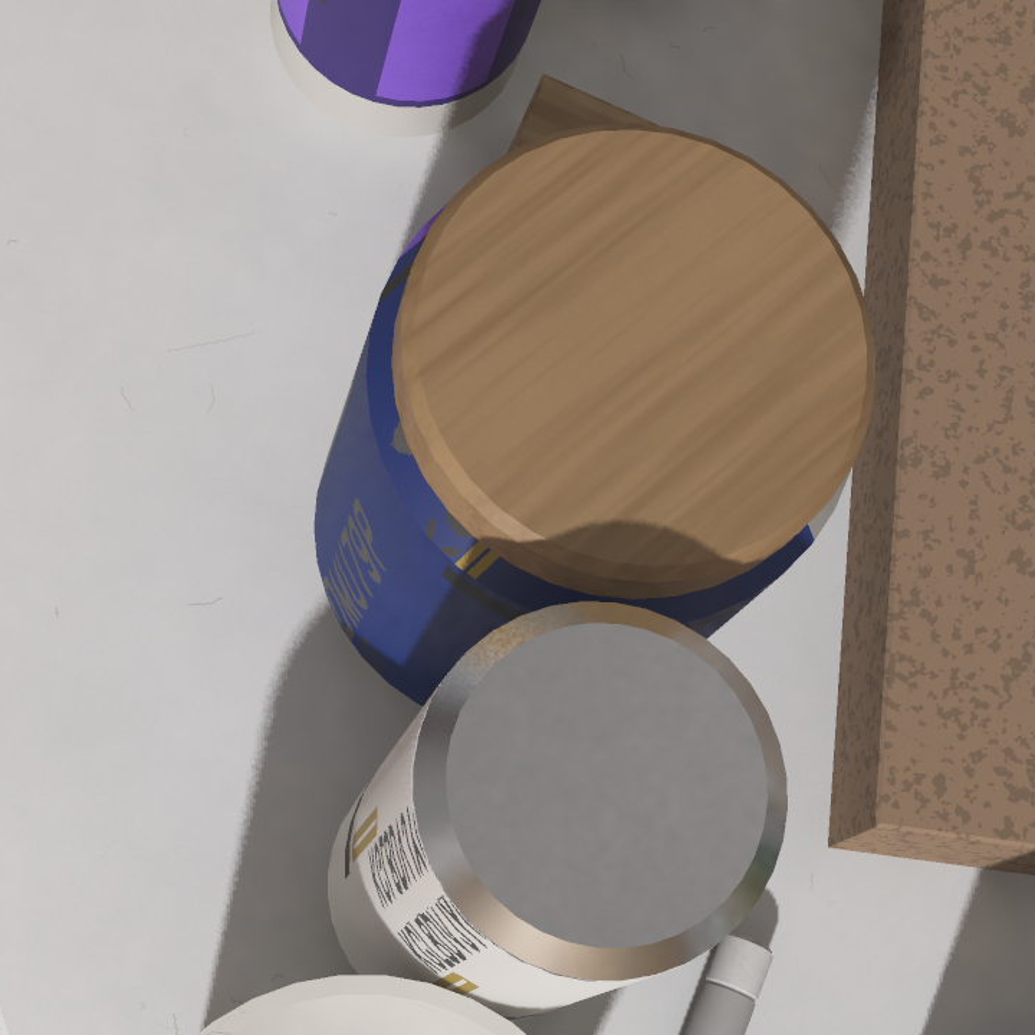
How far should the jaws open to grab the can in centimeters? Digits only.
5.1

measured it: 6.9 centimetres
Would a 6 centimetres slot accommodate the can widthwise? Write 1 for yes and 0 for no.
0

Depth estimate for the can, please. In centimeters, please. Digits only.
44.3

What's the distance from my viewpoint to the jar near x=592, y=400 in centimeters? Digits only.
48.5

